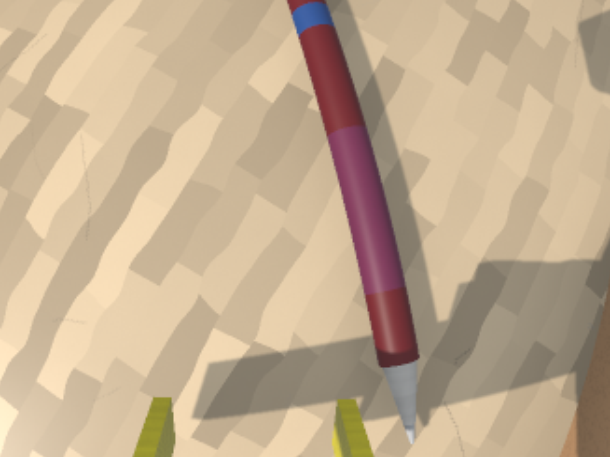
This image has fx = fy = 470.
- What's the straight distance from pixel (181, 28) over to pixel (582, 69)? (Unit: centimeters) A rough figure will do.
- 13cm.
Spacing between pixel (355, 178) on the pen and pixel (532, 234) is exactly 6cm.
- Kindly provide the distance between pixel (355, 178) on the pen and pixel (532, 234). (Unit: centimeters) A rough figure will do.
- 6cm.
